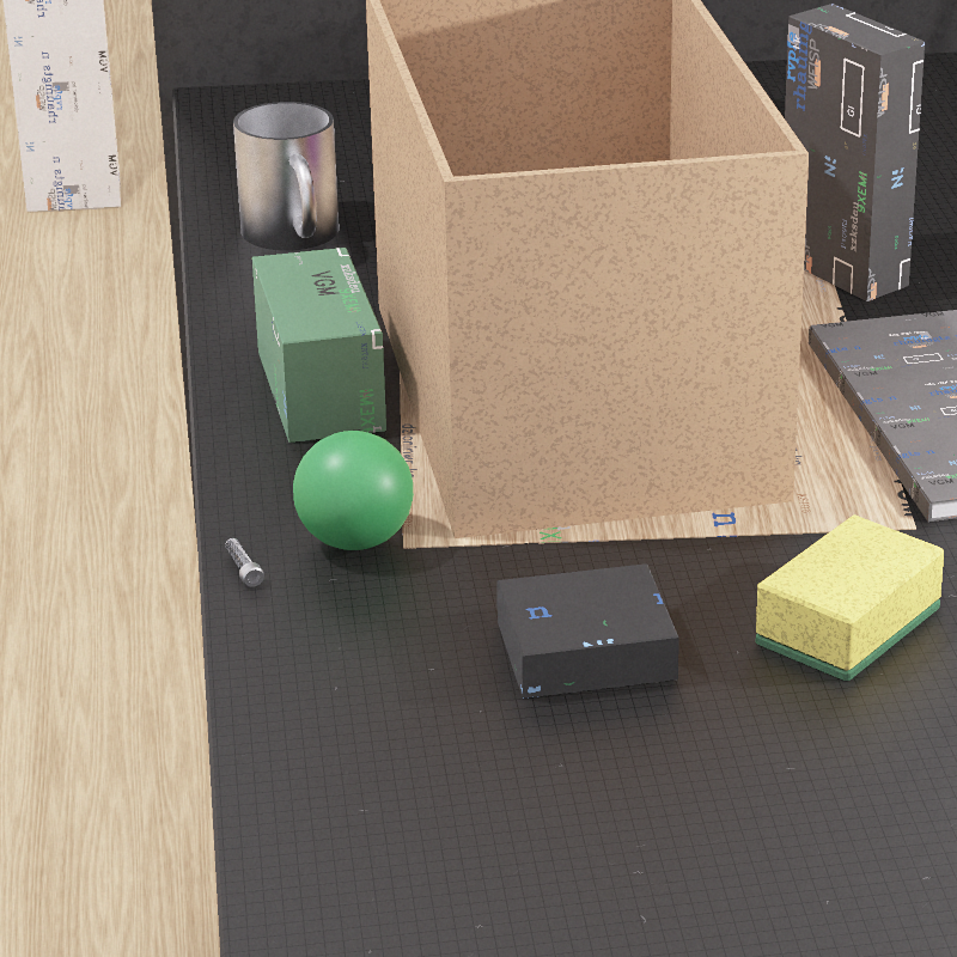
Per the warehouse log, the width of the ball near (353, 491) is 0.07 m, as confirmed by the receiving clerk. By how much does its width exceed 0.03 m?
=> It works out to 0.04 m.
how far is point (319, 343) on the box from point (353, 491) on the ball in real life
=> It comes to 0.16 m.
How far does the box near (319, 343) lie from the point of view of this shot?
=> The camera is 1.71 m from the box near (319, 343).
